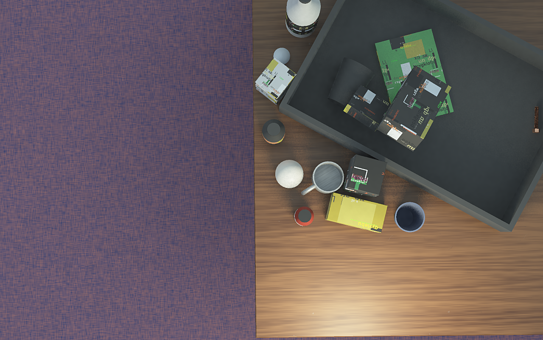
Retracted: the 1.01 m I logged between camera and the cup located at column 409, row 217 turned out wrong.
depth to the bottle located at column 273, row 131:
2.48 m
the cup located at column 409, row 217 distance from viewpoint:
2.58 m
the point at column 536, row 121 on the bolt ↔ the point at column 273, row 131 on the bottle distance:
0.63 m
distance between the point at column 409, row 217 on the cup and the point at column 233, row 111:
0.96 m
